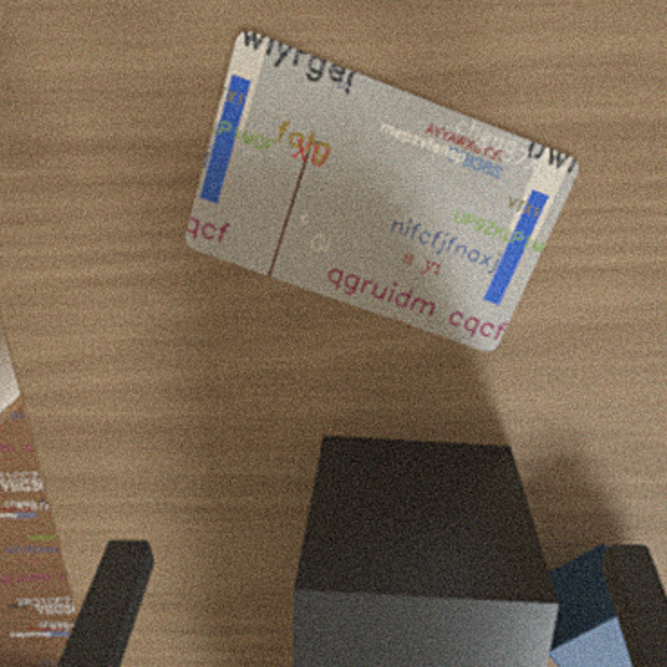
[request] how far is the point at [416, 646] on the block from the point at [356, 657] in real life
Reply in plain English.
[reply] A string stretched from the point at [416, 646] on the block to the point at [356, 657] would measure 0.013 metres.
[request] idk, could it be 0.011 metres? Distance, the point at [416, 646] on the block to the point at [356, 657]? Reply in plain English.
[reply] Measured in 3D, the distance from the point at [416, 646] on the block to the point at [356, 657] is 0.013 metres.
